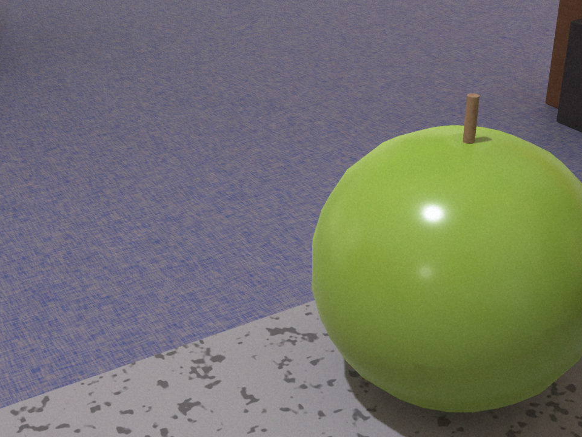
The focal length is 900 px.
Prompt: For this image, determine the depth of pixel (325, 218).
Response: It's roughly 193 mm from the lens.

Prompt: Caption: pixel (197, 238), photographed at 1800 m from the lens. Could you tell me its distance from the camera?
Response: About 1769 mm, going by the photo. Is 1800 m a typo?

